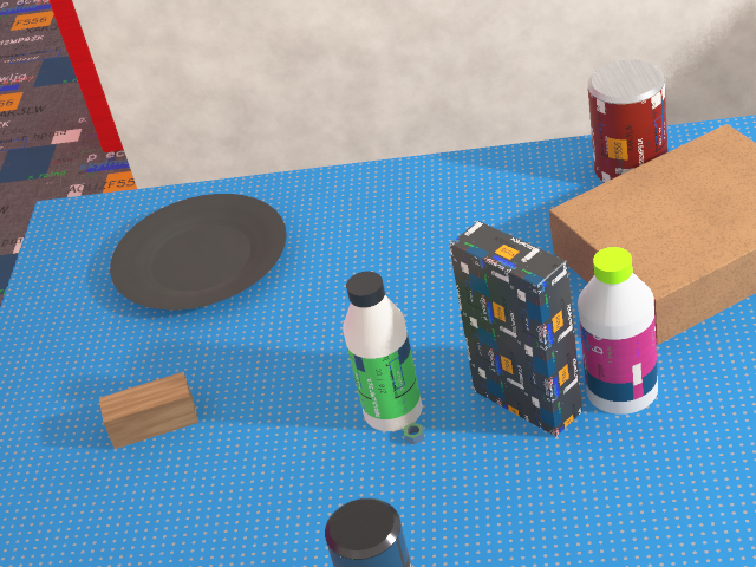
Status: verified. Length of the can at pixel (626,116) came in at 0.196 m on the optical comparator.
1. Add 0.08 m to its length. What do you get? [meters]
0.276 m
